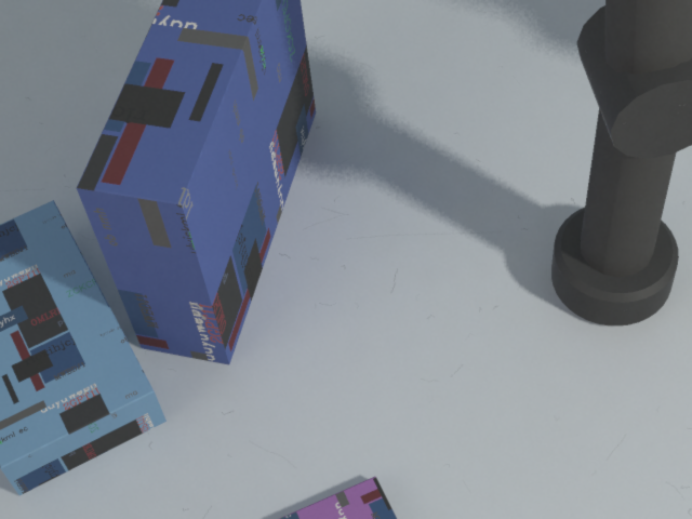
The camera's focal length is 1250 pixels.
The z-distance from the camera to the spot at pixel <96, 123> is 35 inches.
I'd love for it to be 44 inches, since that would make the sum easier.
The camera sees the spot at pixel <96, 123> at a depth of 35 inches.
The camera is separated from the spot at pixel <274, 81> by 30 inches.
